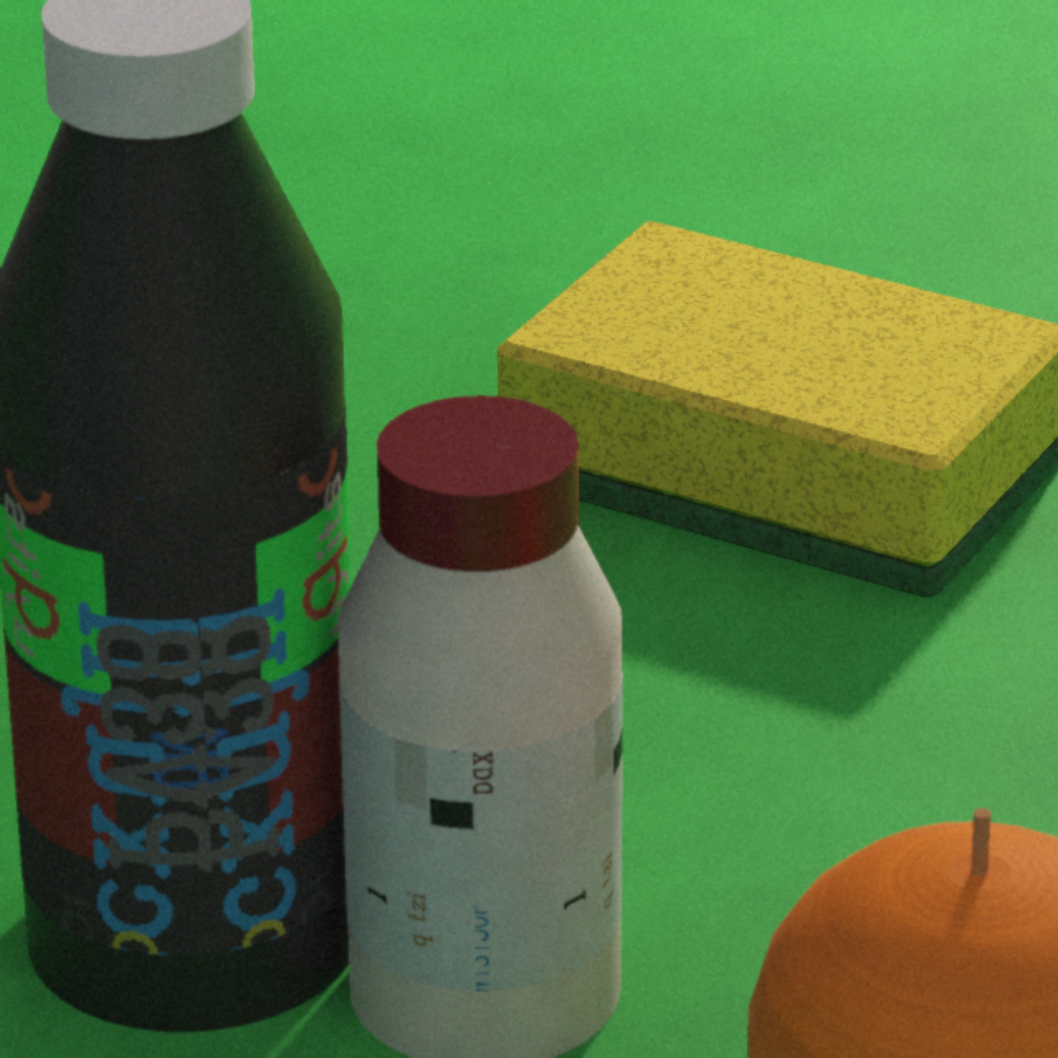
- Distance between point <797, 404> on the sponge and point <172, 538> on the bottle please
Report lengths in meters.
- 0.19 m
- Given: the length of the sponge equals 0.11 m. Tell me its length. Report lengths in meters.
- 0.11 m
